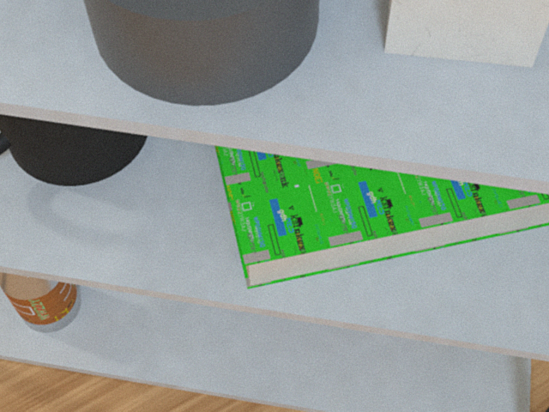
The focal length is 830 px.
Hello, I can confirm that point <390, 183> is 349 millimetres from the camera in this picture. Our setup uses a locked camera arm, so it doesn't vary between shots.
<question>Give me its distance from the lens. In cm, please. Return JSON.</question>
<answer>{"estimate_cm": 34.9}</answer>
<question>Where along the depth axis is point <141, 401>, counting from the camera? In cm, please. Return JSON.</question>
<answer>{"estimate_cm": 45.2}</answer>
